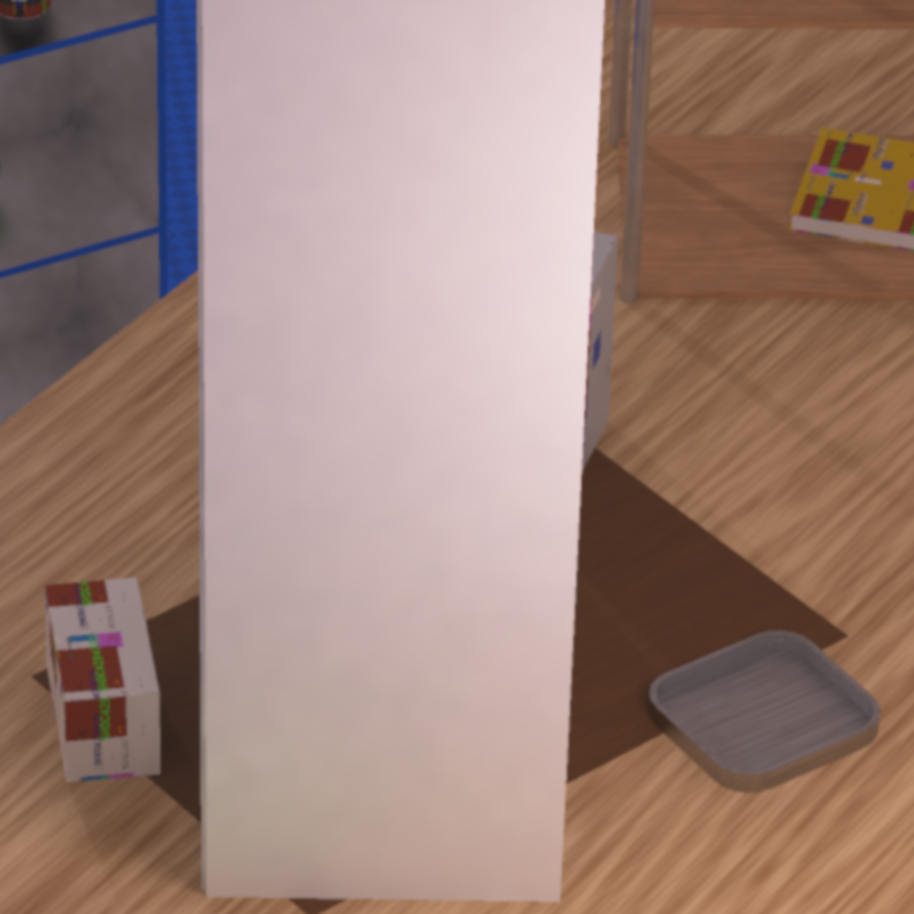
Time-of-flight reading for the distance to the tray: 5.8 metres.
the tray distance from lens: 5.8 metres.
